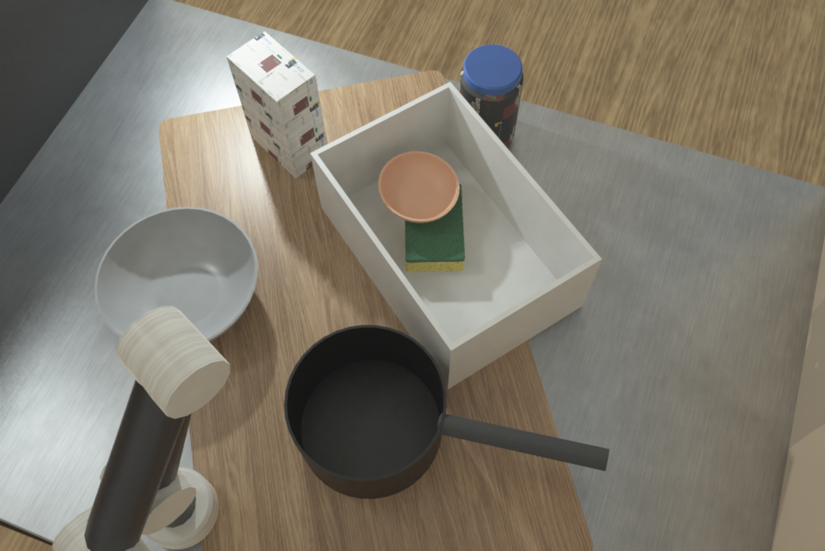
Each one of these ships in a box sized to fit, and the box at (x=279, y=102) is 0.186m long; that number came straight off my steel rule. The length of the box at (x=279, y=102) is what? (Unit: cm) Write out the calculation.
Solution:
Real span = 18.6 cm (from the question)
Answer: 18.6 cm
